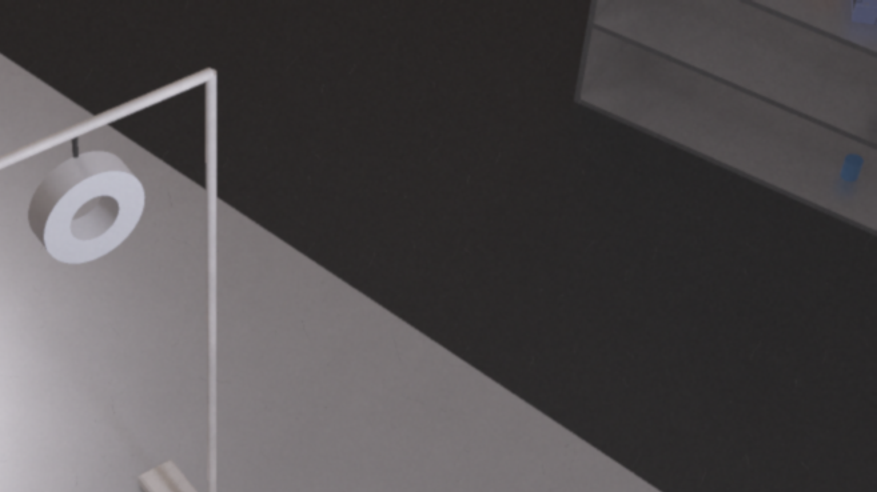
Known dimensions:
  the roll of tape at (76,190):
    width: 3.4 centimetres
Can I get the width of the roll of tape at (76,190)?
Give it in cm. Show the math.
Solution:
Actual size ≈ 3.4 cm (given)
Answer: 3.4 cm
